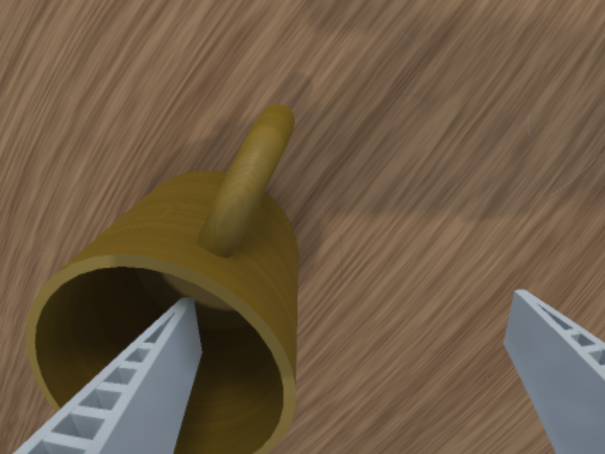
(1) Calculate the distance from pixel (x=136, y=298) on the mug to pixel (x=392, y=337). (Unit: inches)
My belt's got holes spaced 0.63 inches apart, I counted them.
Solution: The 3D distance between pixel (x=136, y=298) on the mug and pixel (x=392, y=337) comes to 5 inches.
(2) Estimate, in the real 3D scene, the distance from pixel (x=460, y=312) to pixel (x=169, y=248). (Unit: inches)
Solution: A string stretched from pixel (x=460, y=312) to pixel (x=169, y=248) would measure 6 inches.
